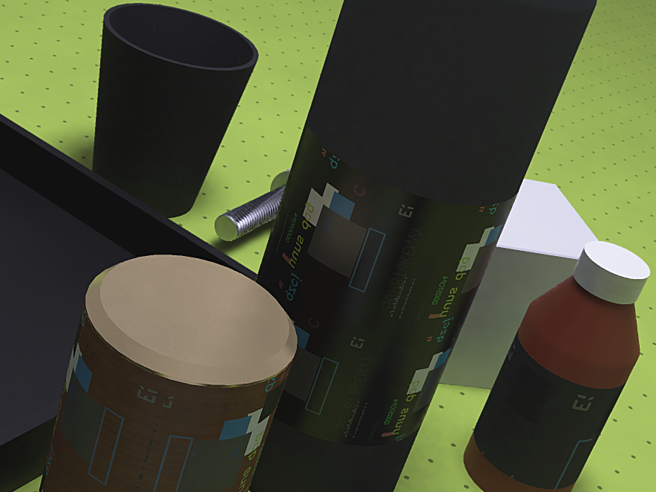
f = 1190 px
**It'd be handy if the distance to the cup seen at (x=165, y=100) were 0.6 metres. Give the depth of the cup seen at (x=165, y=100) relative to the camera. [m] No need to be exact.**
Approximately 0.63 metres

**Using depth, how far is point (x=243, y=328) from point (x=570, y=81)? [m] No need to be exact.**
Approximately 0.81 metres

